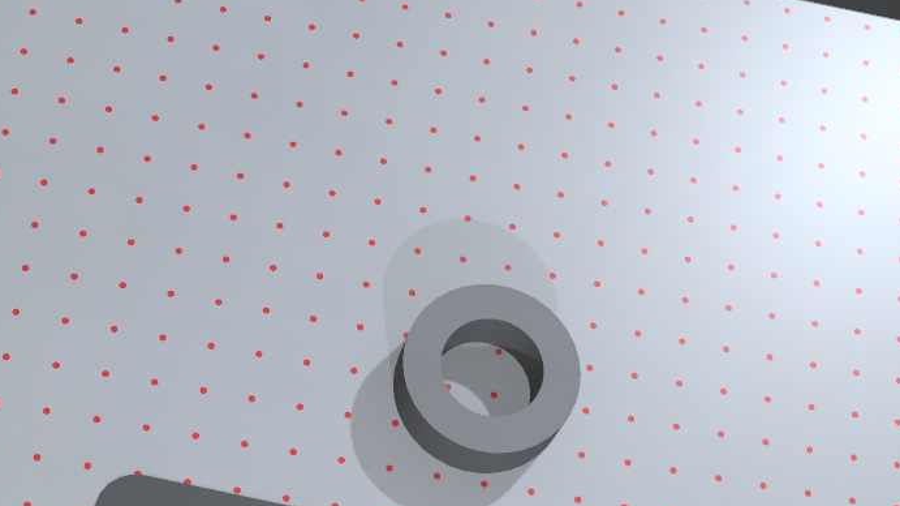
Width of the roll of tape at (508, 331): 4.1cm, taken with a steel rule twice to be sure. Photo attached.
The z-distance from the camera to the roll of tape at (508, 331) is 45cm.
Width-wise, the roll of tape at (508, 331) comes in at 4.1cm.
